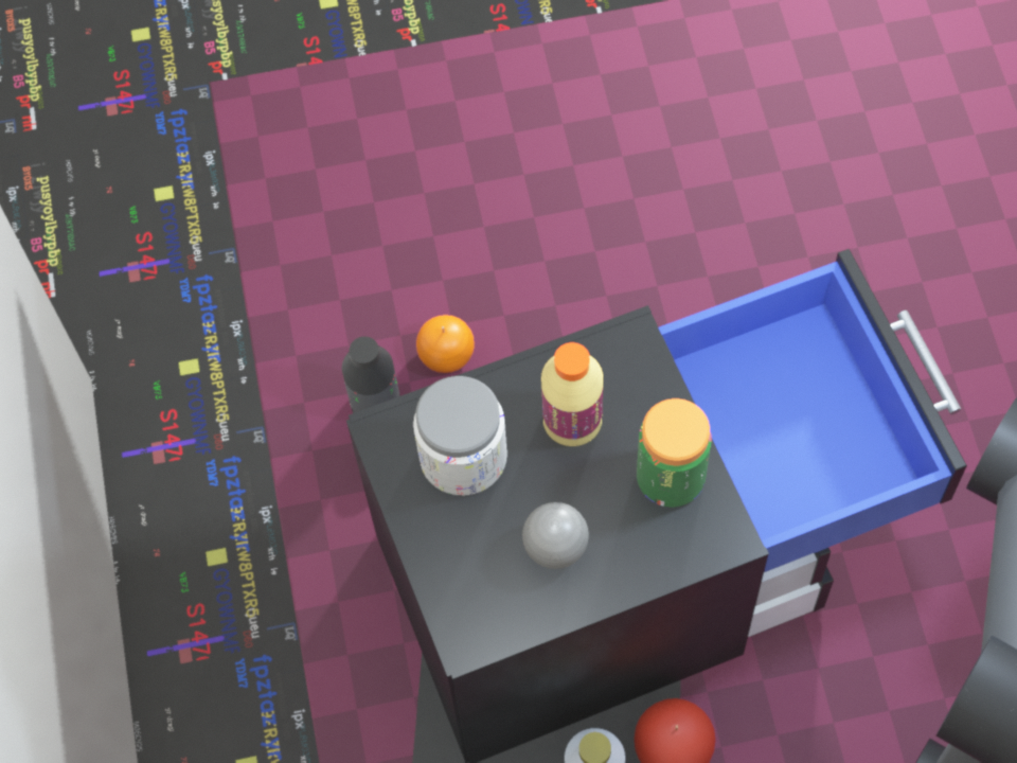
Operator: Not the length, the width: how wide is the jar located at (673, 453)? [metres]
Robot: 0.06
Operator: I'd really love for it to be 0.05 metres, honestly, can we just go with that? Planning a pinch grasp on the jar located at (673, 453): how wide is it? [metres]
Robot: 0.06
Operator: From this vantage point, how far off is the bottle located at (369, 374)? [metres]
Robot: 1.95
